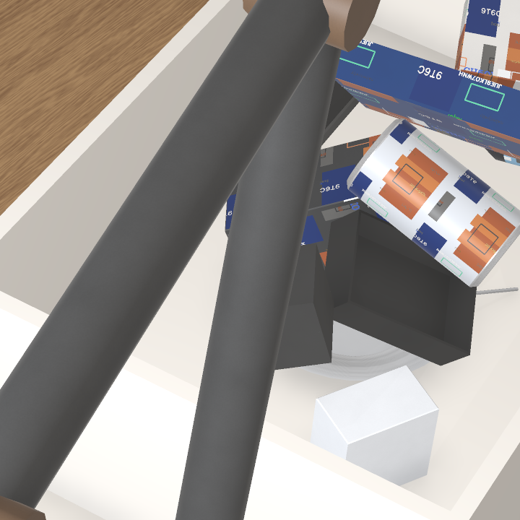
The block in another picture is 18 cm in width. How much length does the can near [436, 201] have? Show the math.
Distance: about 169.7 cm
Endpoints: (370, 148), (503, 255)
Size in the image = sqrt((503 - 370)^2 + (255 - 148)^2) = 171 px
Focal length: about 2380 px
Real size = distance * size in the image / focal length = 169.7 * 171 / 2380 = 12.2 cm
